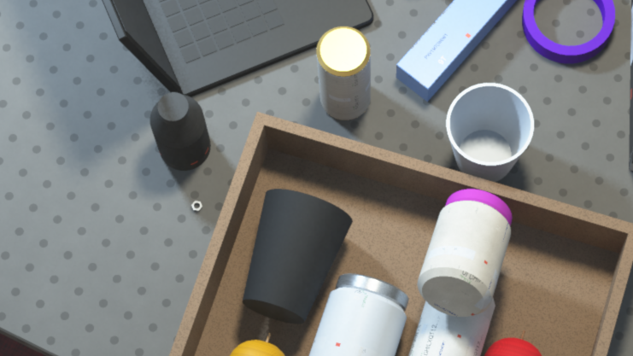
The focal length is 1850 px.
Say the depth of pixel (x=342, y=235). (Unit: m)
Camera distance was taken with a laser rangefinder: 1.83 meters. The answer is 1.83 meters.
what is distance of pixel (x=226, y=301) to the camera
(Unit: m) The camera is 1.87 meters from pixel (x=226, y=301).
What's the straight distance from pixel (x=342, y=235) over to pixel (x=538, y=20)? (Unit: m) It comes to 0.34 meters.
